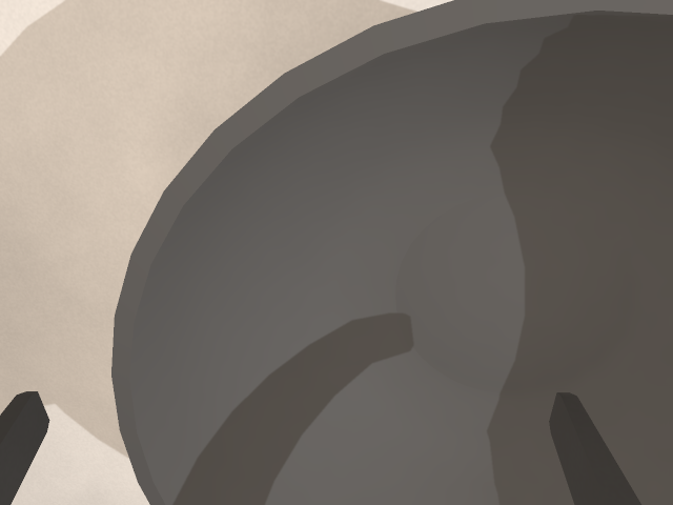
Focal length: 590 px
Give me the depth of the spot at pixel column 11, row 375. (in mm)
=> It's 172 millimetres away.
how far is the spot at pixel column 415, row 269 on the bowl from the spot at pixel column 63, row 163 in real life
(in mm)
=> I'd say 85 millimetres.
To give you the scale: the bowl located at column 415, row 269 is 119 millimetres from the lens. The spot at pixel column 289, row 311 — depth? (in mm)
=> 116 millimetres.
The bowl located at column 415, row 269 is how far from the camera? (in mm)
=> 119 millimetres from the camera.
